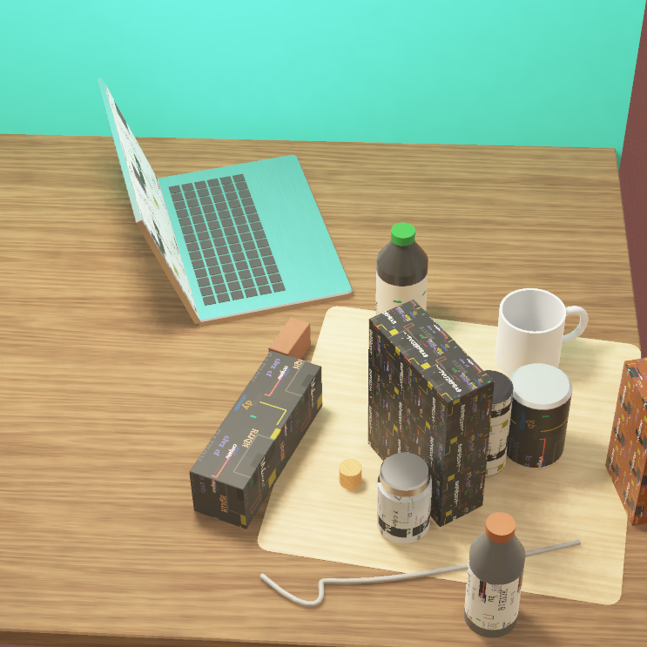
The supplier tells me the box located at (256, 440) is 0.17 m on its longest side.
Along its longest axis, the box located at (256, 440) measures 0.17 m.
